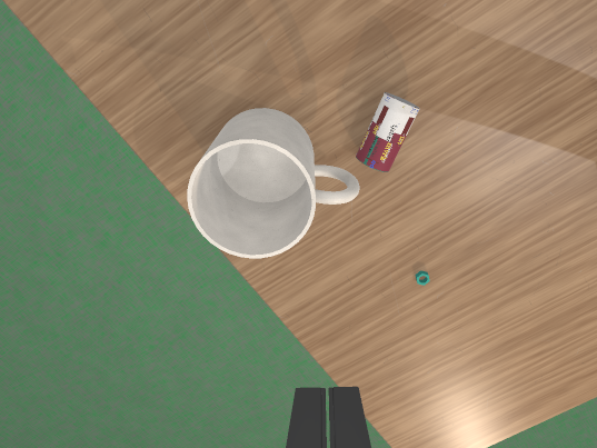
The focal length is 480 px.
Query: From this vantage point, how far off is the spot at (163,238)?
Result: 148.1 centimeters
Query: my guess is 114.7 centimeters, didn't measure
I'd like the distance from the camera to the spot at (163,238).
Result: 148.1 centimeters
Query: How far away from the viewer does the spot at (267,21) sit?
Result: 39.5 centimeters
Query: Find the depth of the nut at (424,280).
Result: 49.2 centimeters
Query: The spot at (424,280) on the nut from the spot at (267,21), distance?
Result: 29.2 centimeters
